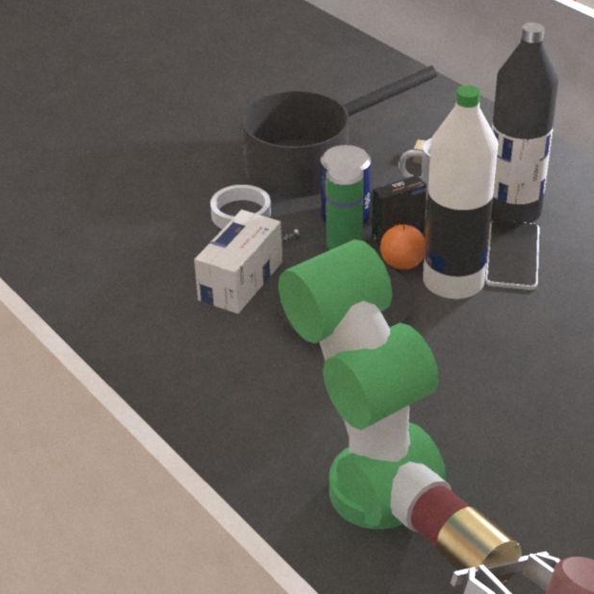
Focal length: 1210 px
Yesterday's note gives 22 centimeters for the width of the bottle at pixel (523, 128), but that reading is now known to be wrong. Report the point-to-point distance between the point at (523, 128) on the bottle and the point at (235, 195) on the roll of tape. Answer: about 46 centimeters
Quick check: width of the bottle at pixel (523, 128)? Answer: about 9 centimeters
